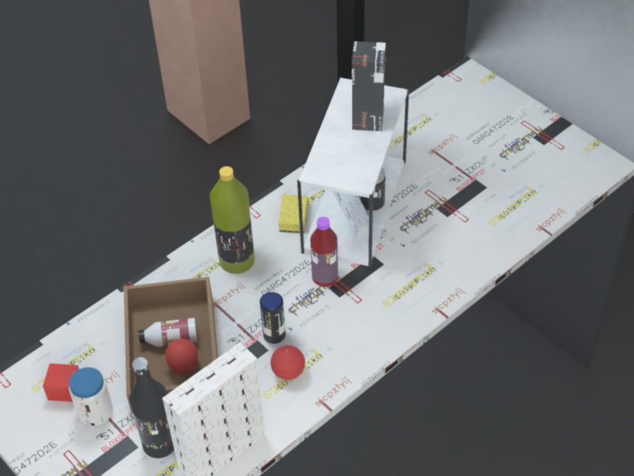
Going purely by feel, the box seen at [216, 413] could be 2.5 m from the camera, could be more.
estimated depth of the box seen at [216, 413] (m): 2.3
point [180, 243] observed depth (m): 4.1
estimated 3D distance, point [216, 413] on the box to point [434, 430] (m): 1.4
